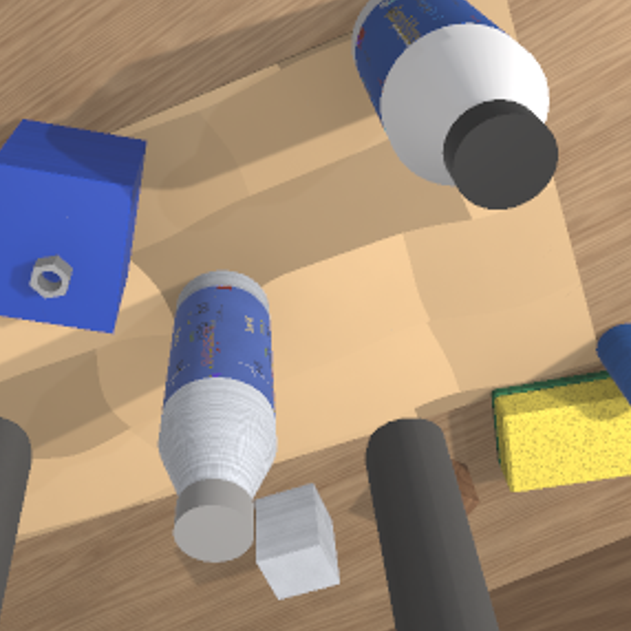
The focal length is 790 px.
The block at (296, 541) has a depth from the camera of 47.1 cm.
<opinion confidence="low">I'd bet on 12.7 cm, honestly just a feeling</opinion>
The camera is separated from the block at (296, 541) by 47.1 cm.
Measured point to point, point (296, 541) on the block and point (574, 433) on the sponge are 16.5 cm apart.
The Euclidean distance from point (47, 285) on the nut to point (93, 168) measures 5.7 cm.
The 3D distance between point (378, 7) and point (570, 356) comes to 23 cm.
